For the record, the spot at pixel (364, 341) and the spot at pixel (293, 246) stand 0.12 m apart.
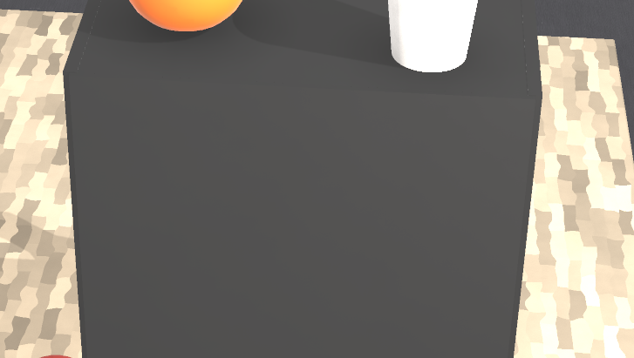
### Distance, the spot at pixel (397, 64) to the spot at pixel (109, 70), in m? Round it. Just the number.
0.24

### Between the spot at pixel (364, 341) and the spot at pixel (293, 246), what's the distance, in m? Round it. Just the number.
0.12

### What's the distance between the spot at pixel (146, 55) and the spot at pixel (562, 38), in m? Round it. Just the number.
1.45

